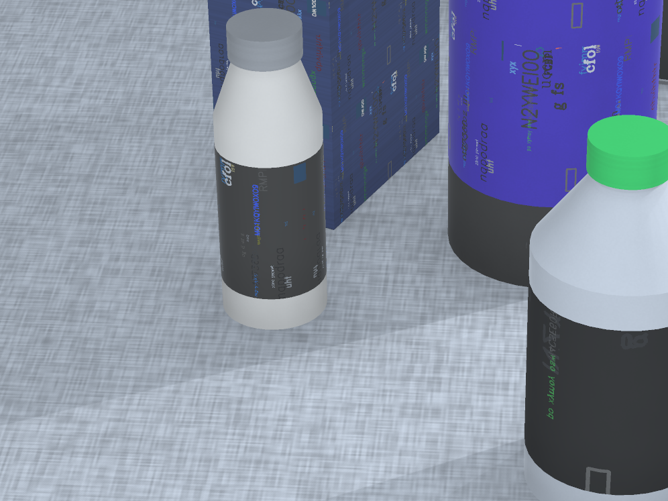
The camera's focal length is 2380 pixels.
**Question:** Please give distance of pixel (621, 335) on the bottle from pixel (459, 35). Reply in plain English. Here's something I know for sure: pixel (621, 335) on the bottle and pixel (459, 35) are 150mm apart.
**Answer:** Measured point to point, pixel (621, 335) on the bottle and pixel (459, 35) are 150mm apart.

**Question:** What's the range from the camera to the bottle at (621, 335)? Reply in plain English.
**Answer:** In camera coordinates, the bottle at (621, 335) has a depth of 632mm.

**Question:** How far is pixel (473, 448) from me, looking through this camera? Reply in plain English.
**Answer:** The depth of pixel (473, 448) is 699mm.

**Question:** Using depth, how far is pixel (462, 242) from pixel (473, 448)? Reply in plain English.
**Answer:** Pixel (462, 242) and pixel (473, 448) are 104mm apart.

